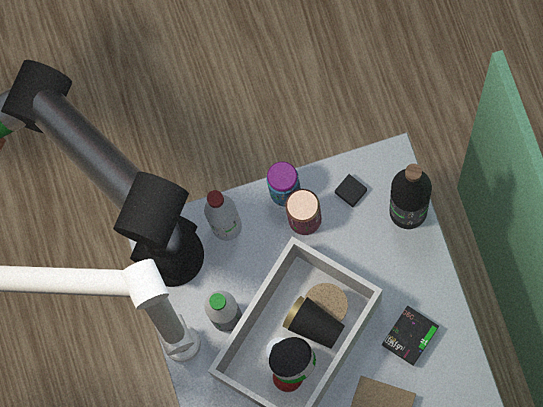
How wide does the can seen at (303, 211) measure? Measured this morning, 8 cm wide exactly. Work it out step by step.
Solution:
Real span = 8.0 cm (from the question)
There's nothing to calculate: the width is 8.0 cm.
